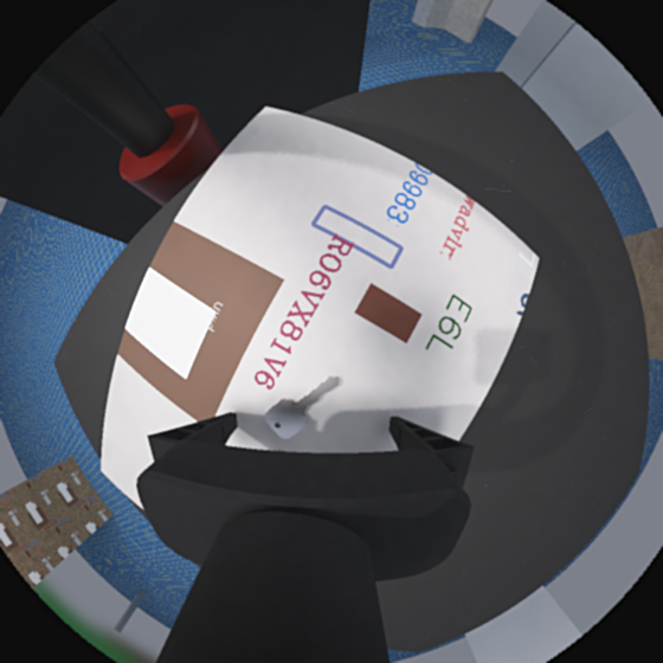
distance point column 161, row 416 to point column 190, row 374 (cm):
5
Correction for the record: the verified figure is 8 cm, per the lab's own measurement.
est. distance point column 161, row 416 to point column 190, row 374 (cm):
8
